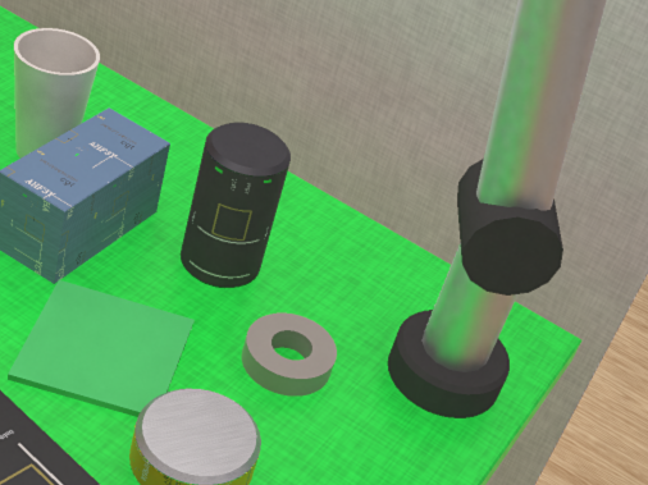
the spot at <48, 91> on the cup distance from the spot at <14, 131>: 102 mm
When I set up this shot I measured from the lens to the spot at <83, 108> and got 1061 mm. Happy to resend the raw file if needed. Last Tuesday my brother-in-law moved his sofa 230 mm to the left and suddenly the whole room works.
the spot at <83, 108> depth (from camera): 1061 mm
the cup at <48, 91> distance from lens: 1025 mm
